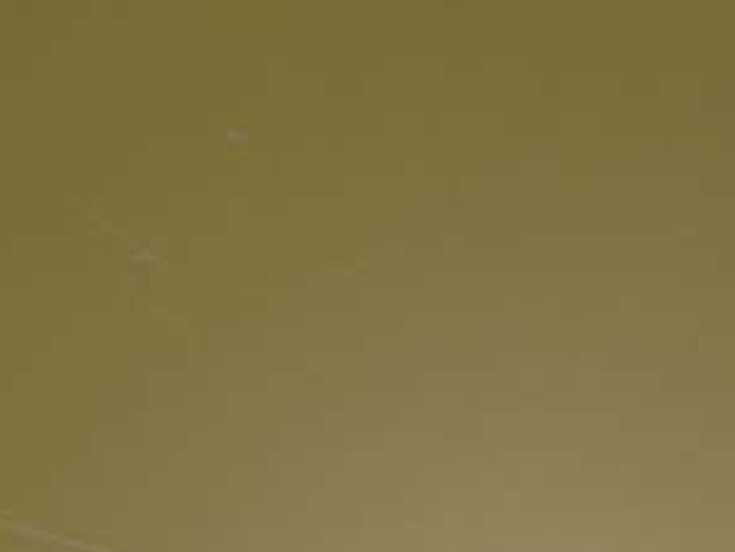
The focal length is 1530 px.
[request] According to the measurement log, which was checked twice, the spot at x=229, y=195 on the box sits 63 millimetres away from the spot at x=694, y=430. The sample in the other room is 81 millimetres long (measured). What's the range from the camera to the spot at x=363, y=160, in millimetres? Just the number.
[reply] 175
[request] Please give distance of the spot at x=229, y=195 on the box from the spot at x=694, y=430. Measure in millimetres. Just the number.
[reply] 63
